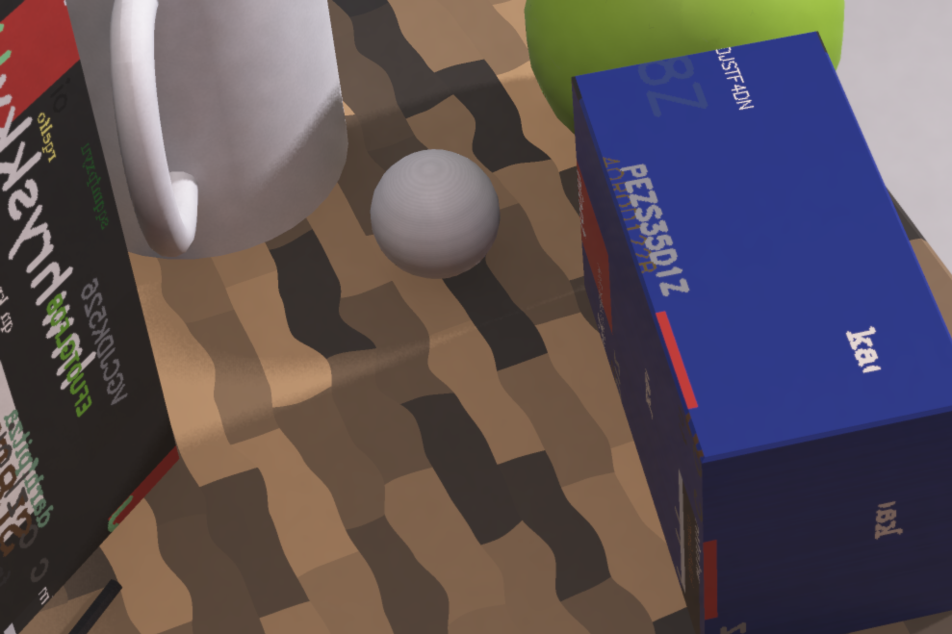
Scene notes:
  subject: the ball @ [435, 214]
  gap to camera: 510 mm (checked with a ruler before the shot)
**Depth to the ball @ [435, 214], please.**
510 mm.

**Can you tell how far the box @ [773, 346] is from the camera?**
440 mm.

